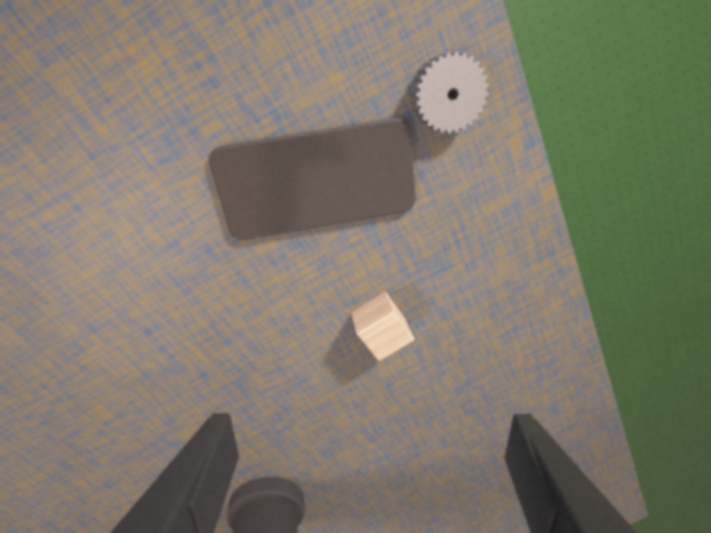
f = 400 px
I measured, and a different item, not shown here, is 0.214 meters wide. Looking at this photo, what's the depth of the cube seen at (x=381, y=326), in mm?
The z-distance from the camera to the cube seen at (x=381, y=326) is 349 mm.

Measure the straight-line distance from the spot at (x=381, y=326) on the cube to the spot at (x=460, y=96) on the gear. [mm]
A straight line from the spot at (x=381, y=326) on the cube to the spot at (x=460, y=96) on the gear would be 196 mm long.

